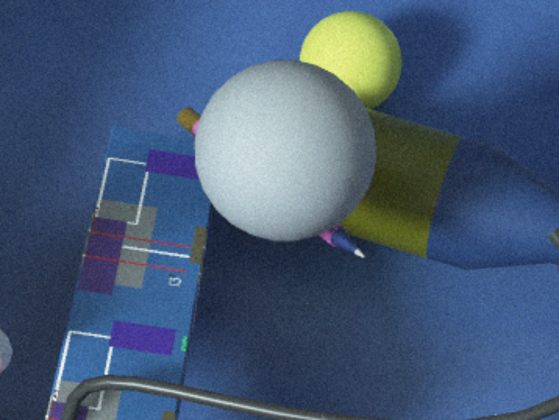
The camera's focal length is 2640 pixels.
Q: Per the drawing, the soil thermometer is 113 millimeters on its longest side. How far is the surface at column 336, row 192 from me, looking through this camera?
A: 949 millimeters
